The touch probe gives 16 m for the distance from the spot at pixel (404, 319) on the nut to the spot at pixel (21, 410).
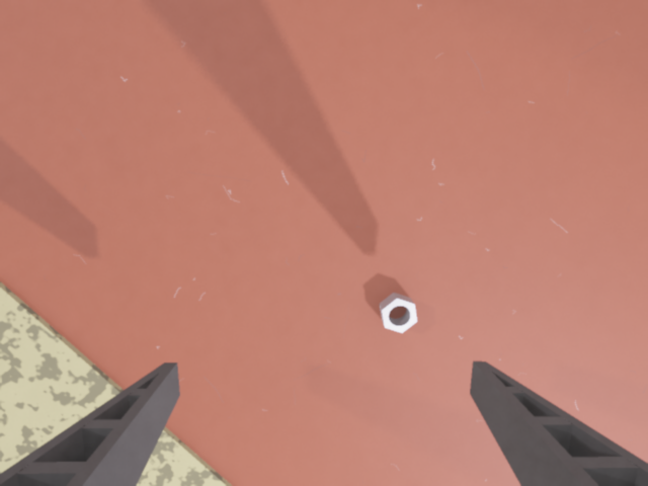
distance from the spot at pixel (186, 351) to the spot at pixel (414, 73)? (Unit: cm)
roughly 14 centimetres
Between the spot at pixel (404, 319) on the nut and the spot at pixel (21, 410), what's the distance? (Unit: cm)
About 16 centimetres, going by the photo. Is 16 m a typo?
